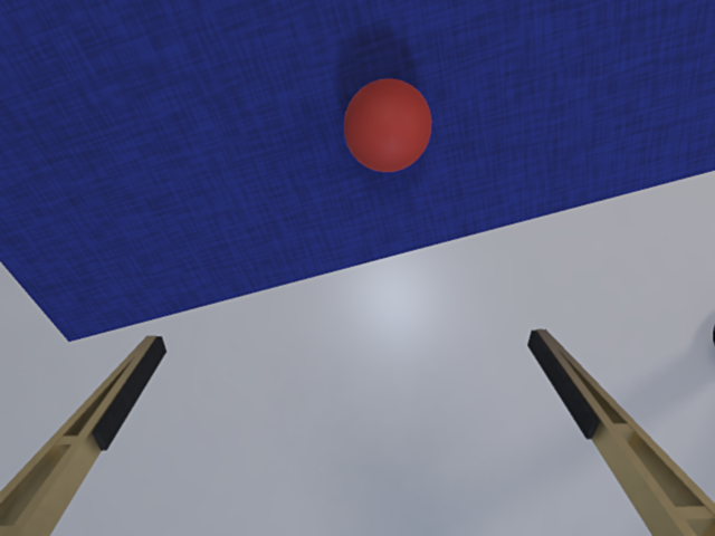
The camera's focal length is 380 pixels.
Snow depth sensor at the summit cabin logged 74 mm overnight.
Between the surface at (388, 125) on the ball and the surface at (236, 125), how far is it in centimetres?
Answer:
8.8
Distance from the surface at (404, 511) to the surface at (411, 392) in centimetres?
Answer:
17.3
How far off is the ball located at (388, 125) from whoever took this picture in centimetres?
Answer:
16.8
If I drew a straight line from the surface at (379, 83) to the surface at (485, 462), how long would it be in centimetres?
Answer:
34.3
